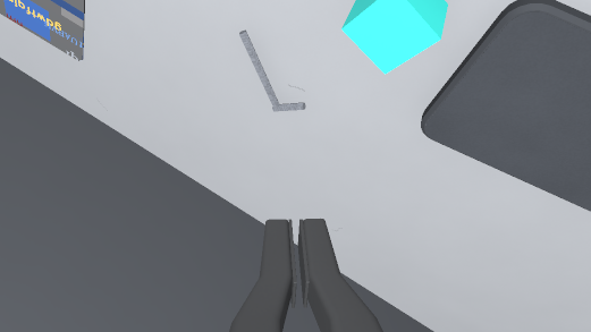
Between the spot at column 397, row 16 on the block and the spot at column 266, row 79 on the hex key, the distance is 8 cm.
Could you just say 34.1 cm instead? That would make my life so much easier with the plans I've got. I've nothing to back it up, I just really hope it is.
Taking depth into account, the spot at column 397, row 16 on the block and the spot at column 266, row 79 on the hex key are 8 cm apart.
